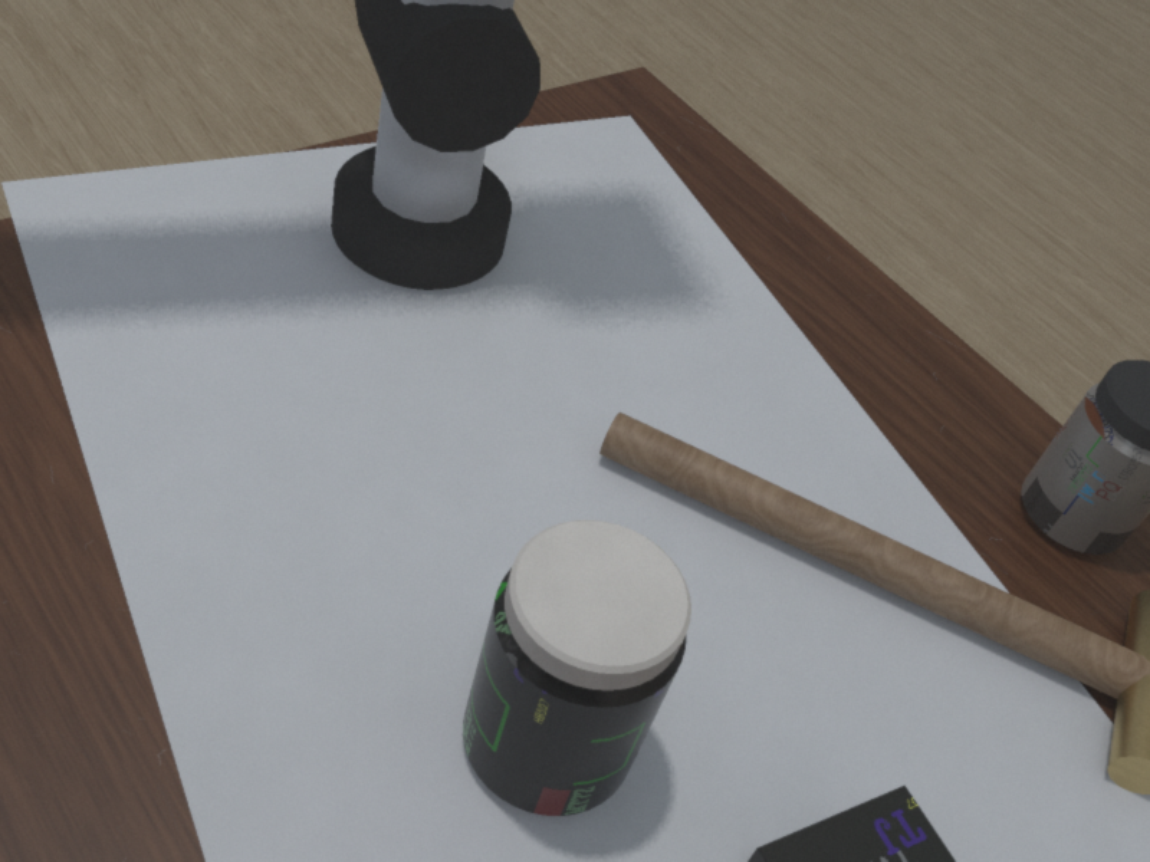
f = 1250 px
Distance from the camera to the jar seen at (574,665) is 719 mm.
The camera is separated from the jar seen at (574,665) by 719 mm.
